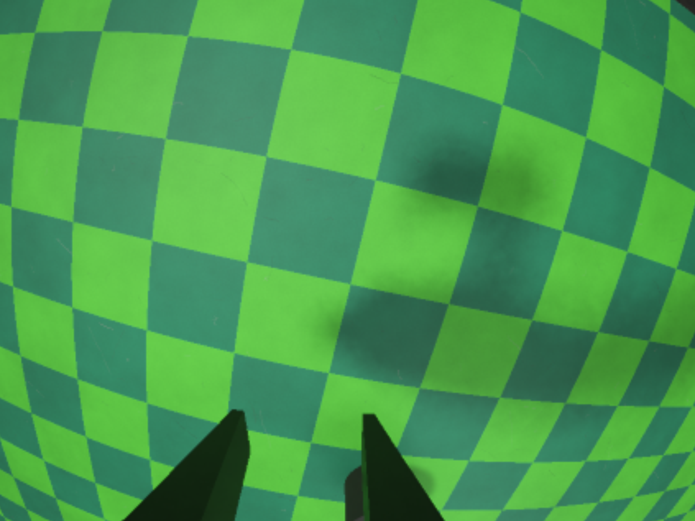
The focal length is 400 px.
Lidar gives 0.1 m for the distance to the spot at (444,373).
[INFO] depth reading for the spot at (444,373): 0.1 m.
